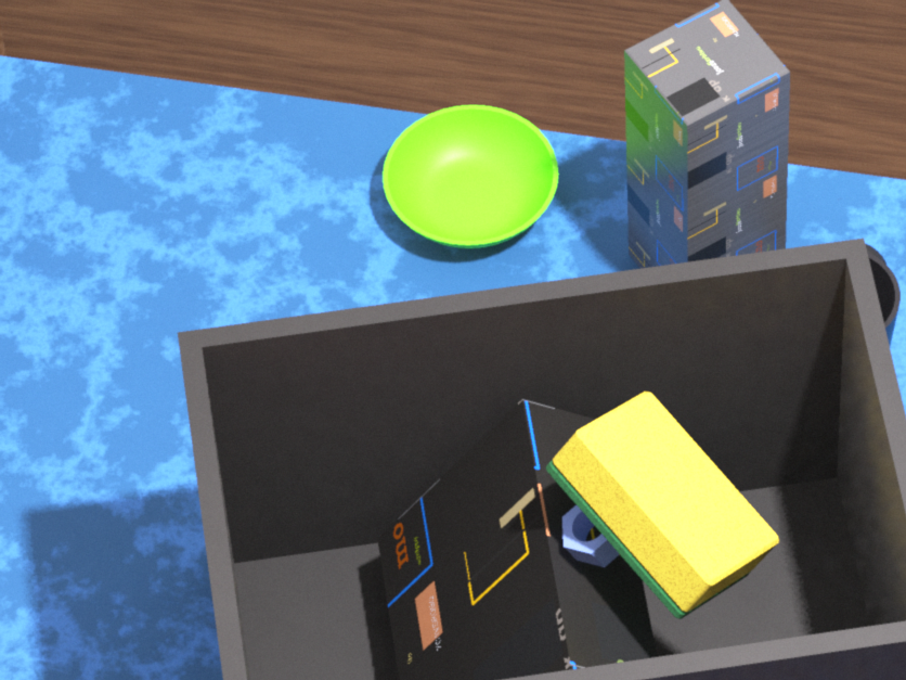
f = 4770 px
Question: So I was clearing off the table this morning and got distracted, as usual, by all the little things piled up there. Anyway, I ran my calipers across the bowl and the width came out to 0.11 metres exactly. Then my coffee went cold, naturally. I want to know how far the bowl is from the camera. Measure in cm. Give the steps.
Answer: Physical span = 11.0 cm (as stated)
Endpoints: (383, 176), (557, 176)
Span in the image = 557 - 383 = 174 px
Distance from the camera = focal length * physical span / span in the image = 4770 * 11.0 / 174 = 301.6 cm
